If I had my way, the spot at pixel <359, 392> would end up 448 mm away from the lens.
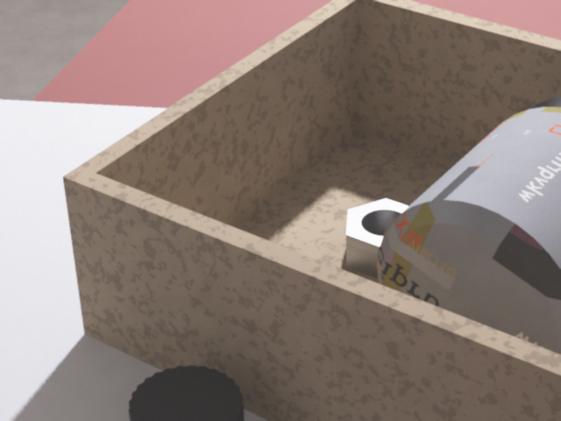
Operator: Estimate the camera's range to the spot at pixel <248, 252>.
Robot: 463 mm
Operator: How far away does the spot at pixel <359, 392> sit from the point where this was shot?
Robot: 463 mm
